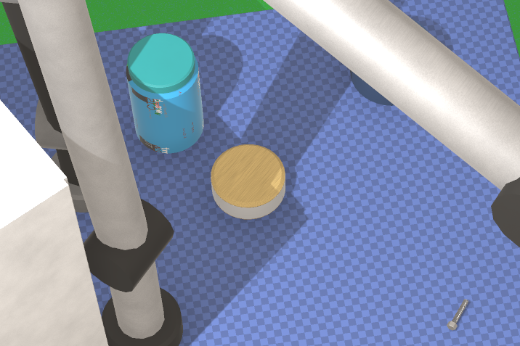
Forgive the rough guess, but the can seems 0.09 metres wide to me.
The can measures 0.08 metres across.
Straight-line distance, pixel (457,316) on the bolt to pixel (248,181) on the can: 0.28 metres.
